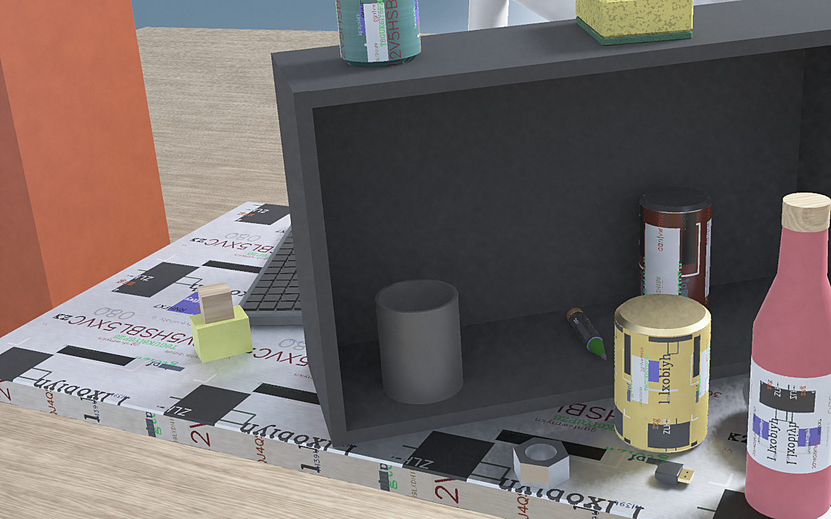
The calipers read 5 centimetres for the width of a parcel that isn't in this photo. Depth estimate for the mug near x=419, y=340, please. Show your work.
Actual span ≈ 7.0 cm
Opposite edges: (379, 344), (460, 339)
Span in the image = √((460 - 379)² + (344 - 339)²) = 81 px
Focal length ≈ 1110 px
Depth = focal length · actual span / span in the image = 1110 · 7.0 / 81 = 95.9 cm
